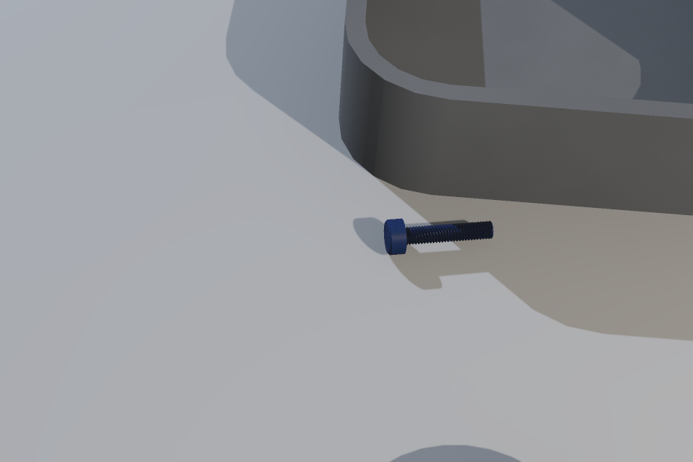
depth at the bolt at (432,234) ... 27.8 cm
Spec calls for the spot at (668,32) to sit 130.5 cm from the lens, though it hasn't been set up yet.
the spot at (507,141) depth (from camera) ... 27.7 cm
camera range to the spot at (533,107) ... 26.5 cm
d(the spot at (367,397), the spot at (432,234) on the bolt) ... 5.9 cm
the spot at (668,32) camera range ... 35.7 cm
